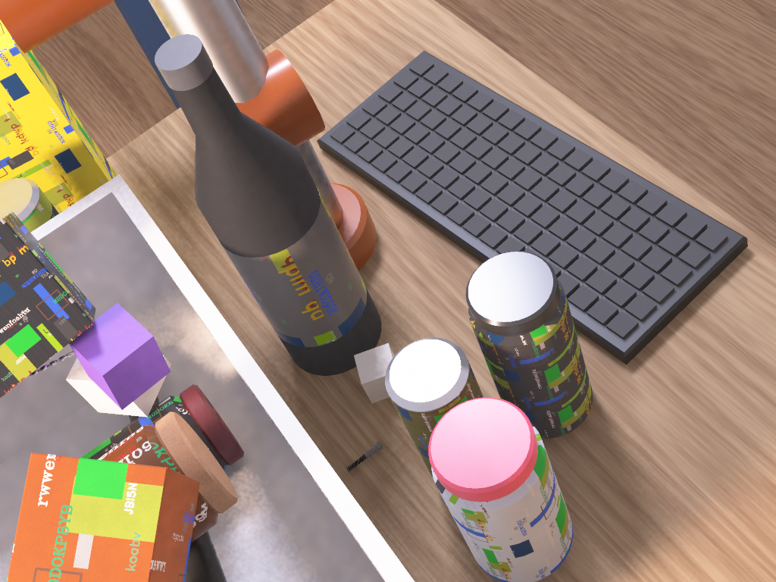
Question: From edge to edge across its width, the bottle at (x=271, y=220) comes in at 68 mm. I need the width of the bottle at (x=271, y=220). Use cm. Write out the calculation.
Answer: Actual span = 6.8 cm (as stated)
No estimate is needed, so the answer is 6.8 cm.
